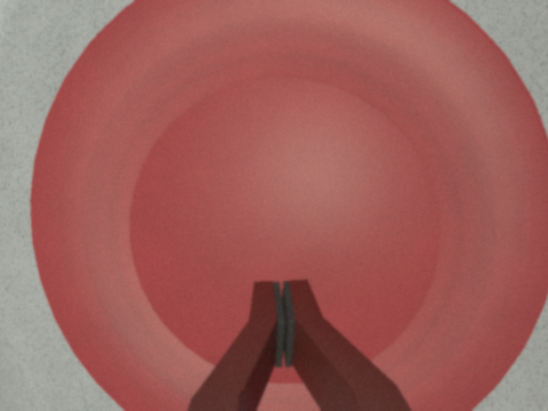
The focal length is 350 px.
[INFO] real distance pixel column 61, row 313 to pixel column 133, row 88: 11.8 cm.
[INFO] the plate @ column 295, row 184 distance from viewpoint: 13.9 cm.
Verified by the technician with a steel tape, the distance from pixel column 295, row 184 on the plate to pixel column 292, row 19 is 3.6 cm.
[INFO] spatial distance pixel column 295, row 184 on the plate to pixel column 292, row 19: 3.6 cm.
